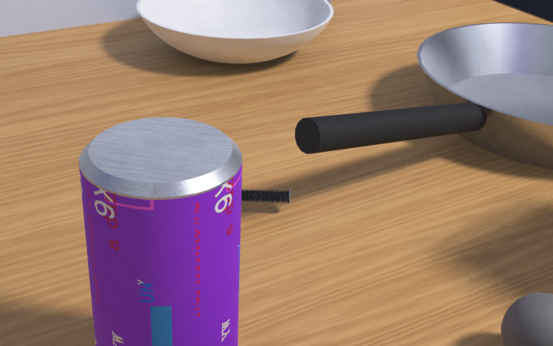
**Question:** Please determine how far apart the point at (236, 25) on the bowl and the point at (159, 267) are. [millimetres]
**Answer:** 548 mm

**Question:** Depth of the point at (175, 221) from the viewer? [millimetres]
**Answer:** 294 mm

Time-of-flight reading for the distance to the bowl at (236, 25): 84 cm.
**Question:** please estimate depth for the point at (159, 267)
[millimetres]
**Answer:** 312 mm

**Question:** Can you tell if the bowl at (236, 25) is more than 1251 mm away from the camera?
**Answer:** No

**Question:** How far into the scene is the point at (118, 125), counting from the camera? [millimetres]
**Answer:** 340 mm

